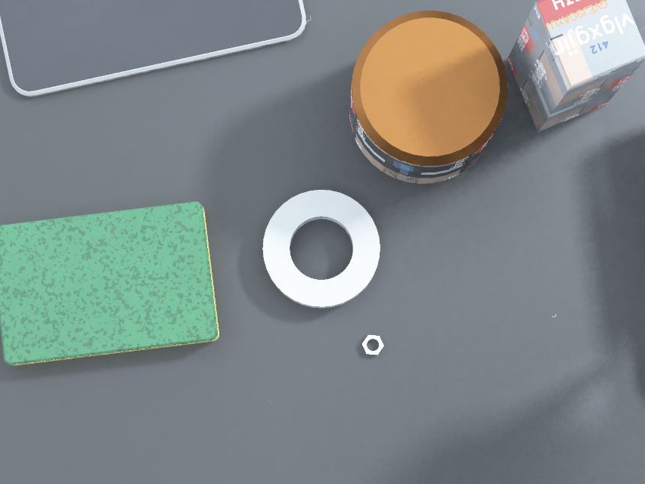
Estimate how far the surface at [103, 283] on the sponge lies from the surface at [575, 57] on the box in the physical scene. 0.29 metres.
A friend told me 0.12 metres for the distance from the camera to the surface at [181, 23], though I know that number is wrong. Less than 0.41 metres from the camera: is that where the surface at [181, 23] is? No.
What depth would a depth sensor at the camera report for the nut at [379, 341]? 1.44 metres.
